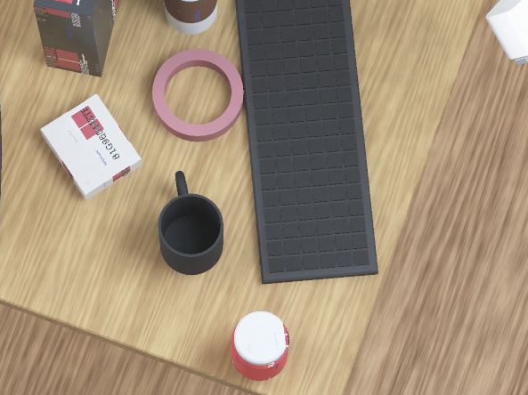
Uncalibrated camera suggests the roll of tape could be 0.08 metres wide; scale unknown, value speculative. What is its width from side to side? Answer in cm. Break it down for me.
Distance from the camera: about 275.4 cm
Edge pixels: (152, 95), (242, 95)
Size in the image = 242 - 152 = 90 px
Focal length: about 2450 px
Actual size = distance from the camera * size in the image / focal length = 275.4 * 90 / 2450 = 10.1 cm
